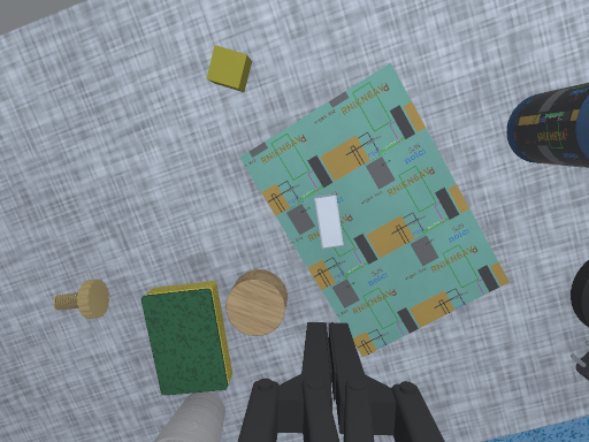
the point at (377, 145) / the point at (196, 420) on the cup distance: 30.5 cm
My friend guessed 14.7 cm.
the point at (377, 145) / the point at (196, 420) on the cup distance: 30.5 cm
